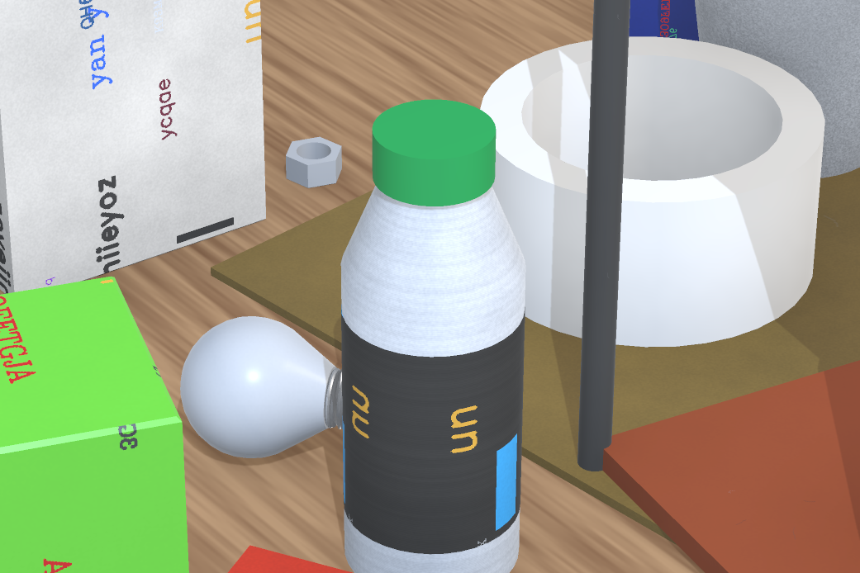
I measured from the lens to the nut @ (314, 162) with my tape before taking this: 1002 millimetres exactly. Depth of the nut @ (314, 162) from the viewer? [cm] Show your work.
Depth ≈ 100.2 cm (from the question)
No estimate is needed, so the answer is 100.2 cm.
